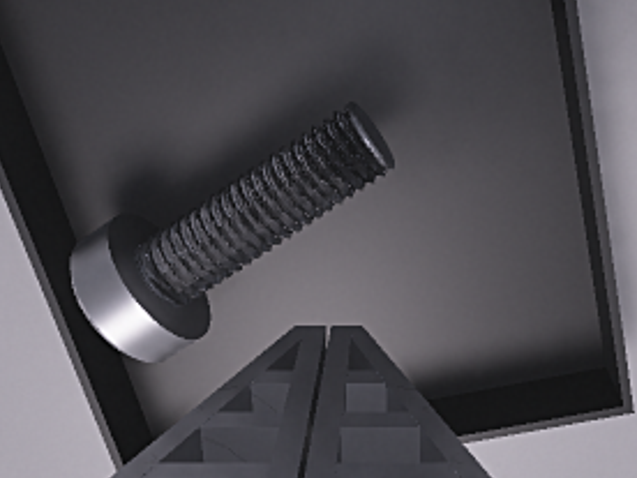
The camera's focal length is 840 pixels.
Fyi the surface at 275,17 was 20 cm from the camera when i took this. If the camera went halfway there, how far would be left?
That comes to 10 cm.
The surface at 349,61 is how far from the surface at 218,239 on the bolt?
I get 5.3 cm.
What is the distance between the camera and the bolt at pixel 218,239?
The camera is 19.3 cm from the bolt at pixel 218,239.
